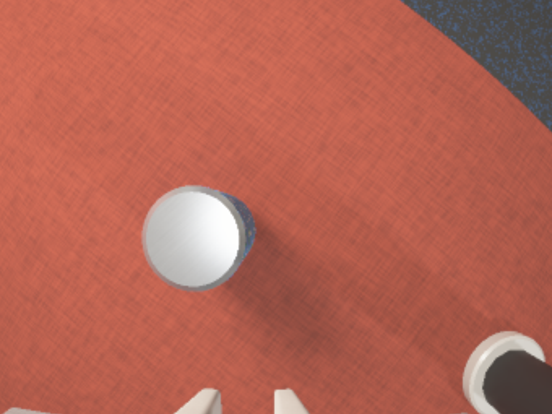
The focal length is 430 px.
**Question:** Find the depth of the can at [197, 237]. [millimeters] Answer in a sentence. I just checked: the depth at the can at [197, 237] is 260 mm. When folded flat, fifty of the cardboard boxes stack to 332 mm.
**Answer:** That's 260 mm.

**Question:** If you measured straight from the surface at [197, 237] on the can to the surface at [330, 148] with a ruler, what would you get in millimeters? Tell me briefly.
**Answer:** 171 mm

